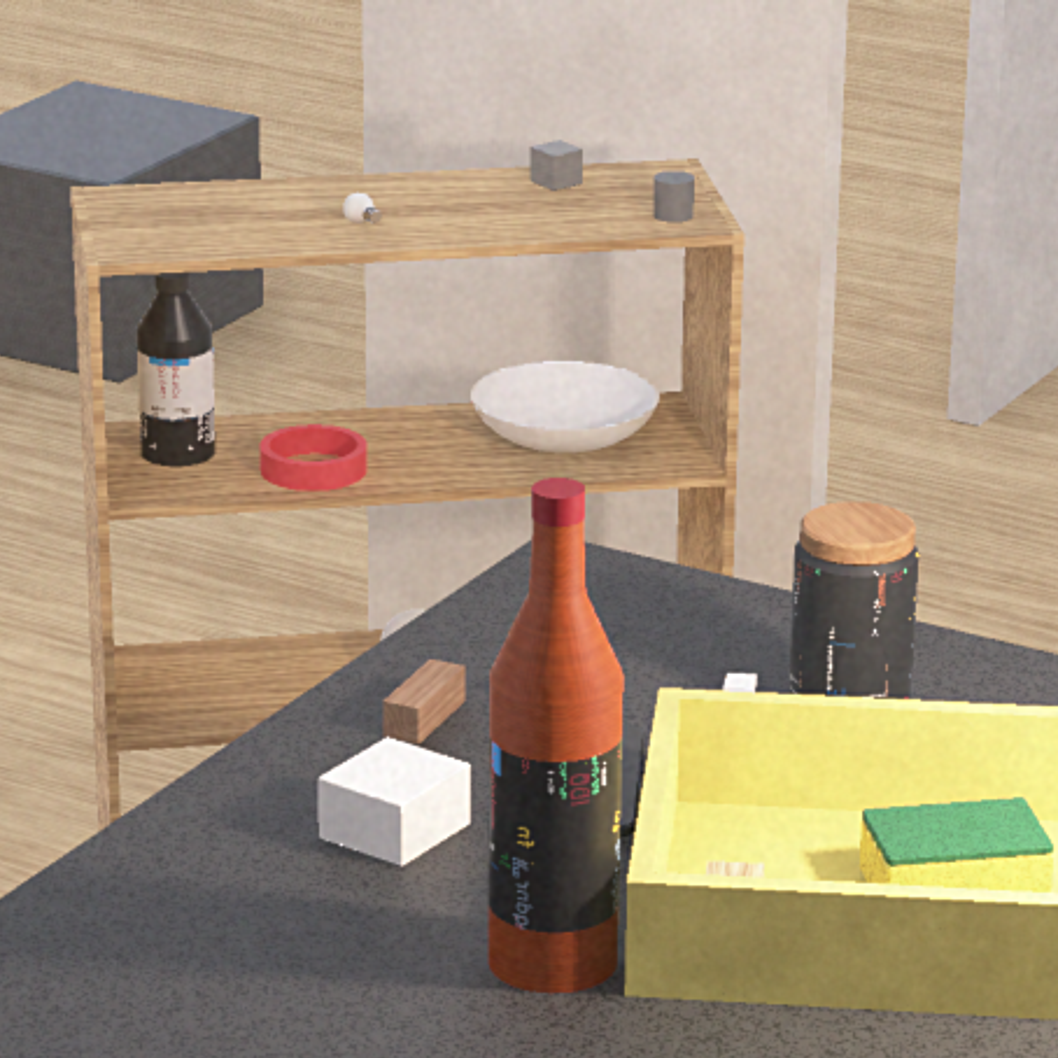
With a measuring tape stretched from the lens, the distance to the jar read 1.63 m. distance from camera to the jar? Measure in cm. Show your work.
Distance from the camera ≈ 163.0 cm, as given
There's nothing to calculate: the depth is 163.0 cm.
